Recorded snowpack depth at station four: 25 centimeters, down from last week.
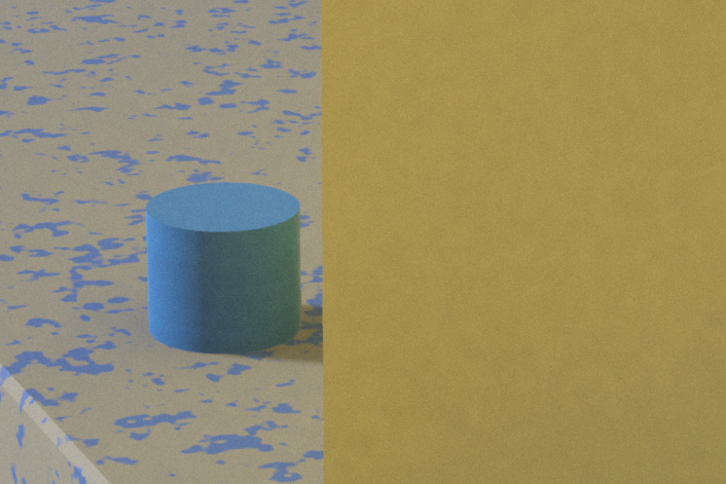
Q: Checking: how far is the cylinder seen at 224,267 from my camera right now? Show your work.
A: Actual span ≈ 3.1 cm
Edge pixels: (147, 268), (300, 267)
Apparent span = √((300 - 147)² + (268 - 267)²) = 153 px
Focal length ≈ 3080 px
Depth = focal length × actual span / apparent span = 3080 × 3.1 / 153 = 62.4 cm
